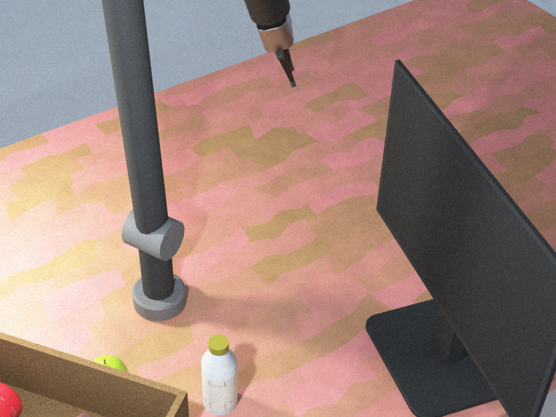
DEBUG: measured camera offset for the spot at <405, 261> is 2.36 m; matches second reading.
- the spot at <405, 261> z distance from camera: 2.36 m
